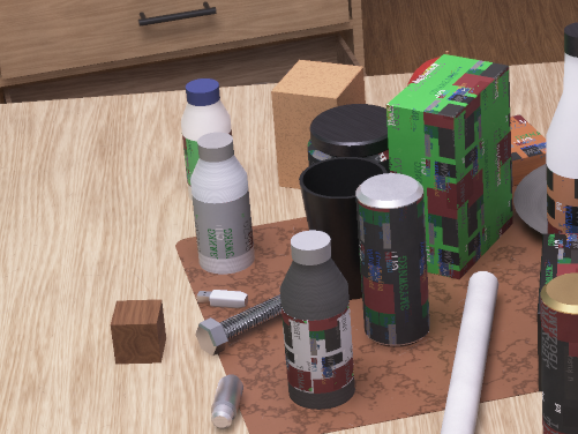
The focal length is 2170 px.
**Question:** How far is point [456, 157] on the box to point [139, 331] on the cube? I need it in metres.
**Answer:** 0.29 m.

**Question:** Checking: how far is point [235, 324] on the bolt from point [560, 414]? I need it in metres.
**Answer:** 0.31 m.

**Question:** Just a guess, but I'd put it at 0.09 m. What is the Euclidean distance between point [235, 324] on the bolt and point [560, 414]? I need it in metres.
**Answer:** 0.31 m.

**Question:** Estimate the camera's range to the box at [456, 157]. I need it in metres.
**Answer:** 1.77 m.

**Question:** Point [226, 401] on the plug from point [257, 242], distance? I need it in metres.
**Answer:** 0.28 m.

